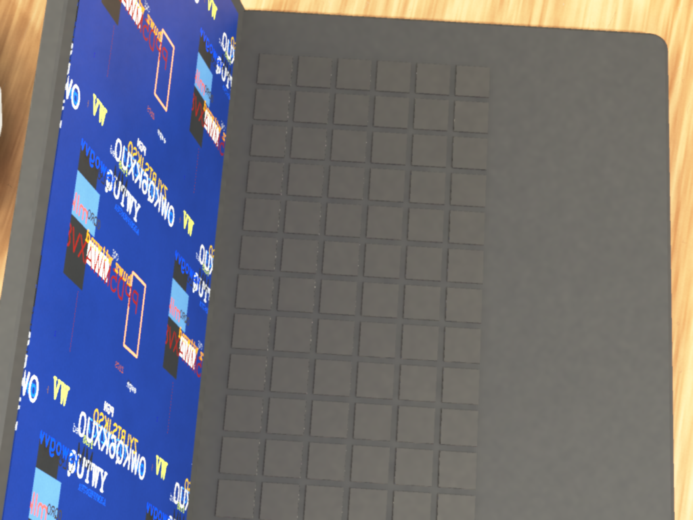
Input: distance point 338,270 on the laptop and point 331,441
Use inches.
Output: 3.1 inches
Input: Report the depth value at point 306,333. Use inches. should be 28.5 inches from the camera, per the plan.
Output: 26.8 inches
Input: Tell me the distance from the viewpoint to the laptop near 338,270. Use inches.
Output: 27.3 inches
